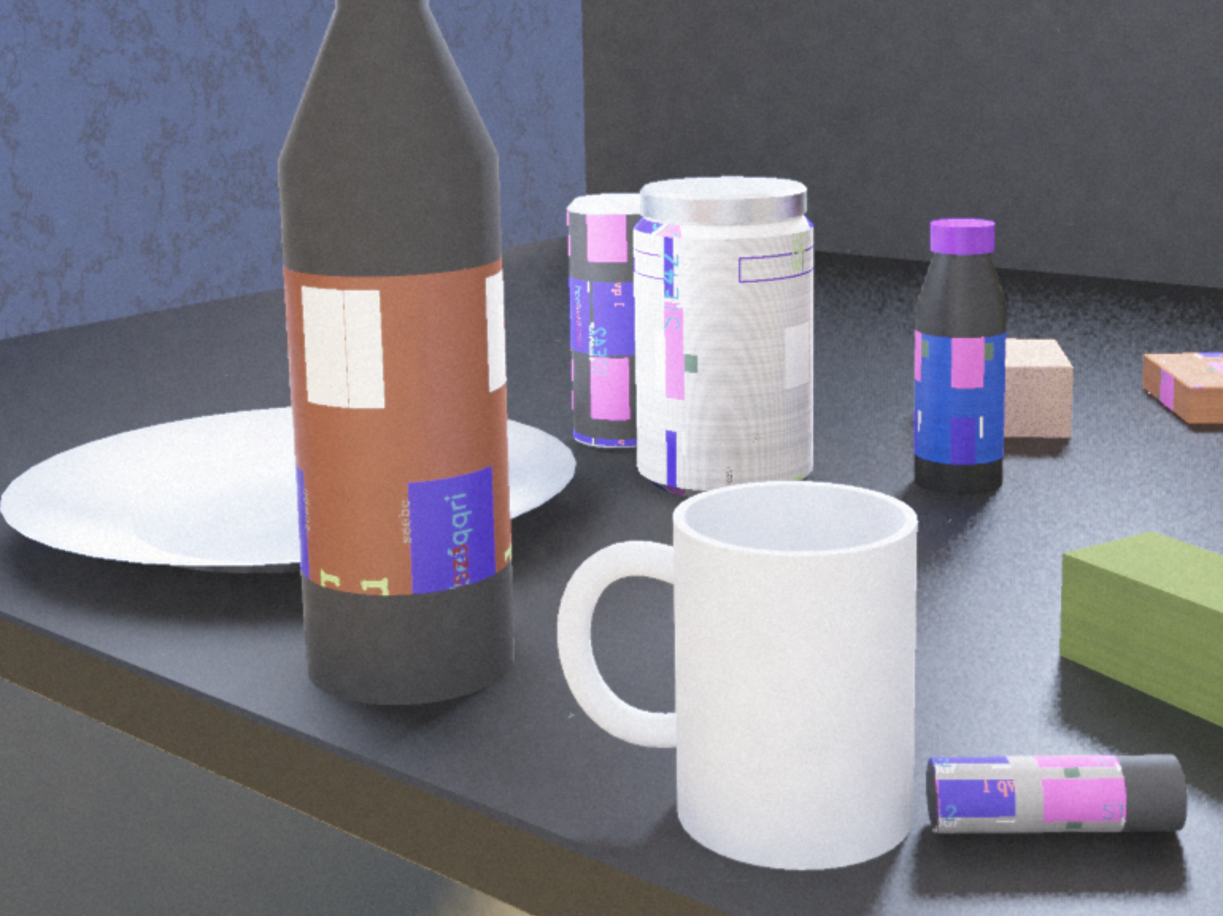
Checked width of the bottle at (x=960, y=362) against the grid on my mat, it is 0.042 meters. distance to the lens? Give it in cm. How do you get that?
Actual size ≈ 4.2 cm (your figure)
Edge pixels: (915, 355), (1004, 356)
Size in the image = √((1004 − 915)² + (356 − 355)²) = 89 px
Focal length ≈ 1660 px
Distance from the camera = focal length × actual size / size in the image = 1660 × 4.2 / 89 = 78.3 cm
